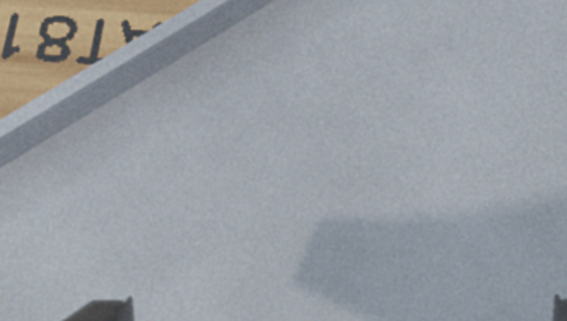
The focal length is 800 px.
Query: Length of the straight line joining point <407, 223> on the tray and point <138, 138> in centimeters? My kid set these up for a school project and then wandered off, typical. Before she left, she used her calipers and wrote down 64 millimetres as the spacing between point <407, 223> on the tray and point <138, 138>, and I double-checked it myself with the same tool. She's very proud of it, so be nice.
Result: 6.4
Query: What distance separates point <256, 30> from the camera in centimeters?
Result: 19.5
